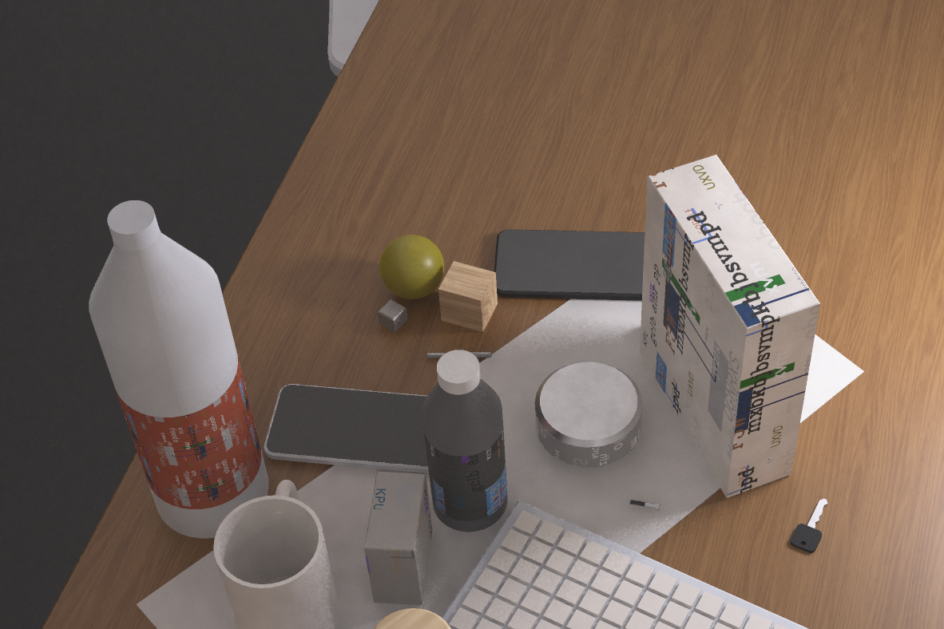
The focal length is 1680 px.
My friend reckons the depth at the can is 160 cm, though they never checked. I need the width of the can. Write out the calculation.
Depth ≈ 131.5 cm
Endpoints: (535, 414), (641, 414)
Size in the image = 641 - 535 = 106 px
Real size = depth × size in the image / focal length = 131.5 × 106 / 1680 = 8.3 cm
